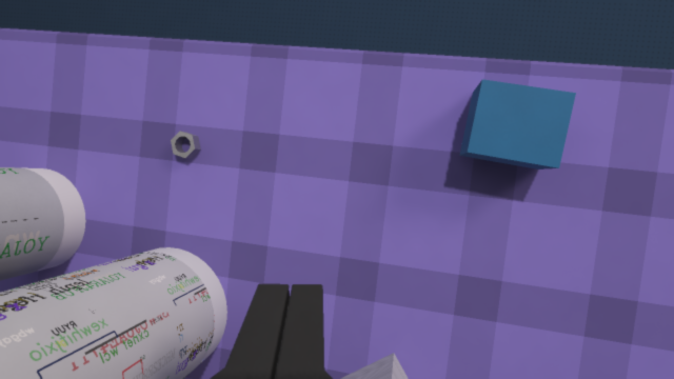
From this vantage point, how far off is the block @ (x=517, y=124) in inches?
Maybe 6.7 inches.

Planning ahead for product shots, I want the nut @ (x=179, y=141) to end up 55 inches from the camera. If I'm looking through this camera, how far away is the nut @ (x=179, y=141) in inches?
I'd say 8.8 inches.

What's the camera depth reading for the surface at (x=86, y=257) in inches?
Its depth is about 9.4 inches.

